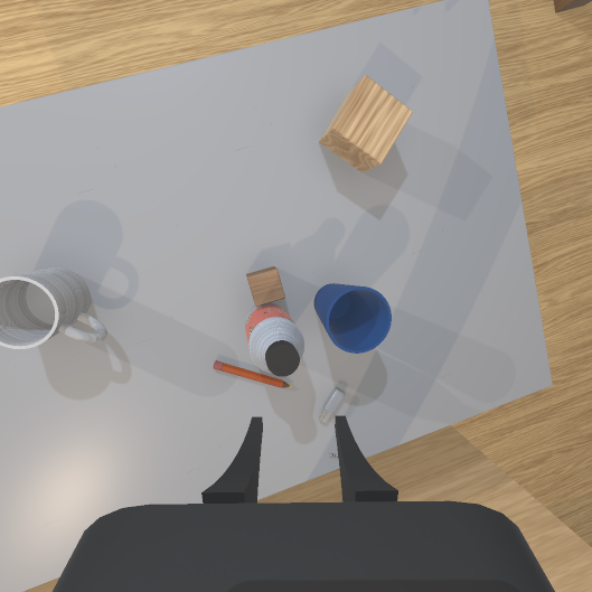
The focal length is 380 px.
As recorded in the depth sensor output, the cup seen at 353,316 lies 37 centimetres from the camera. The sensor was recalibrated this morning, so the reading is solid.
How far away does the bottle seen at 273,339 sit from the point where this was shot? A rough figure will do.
28 centimetres
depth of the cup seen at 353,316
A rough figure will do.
37 centimetres
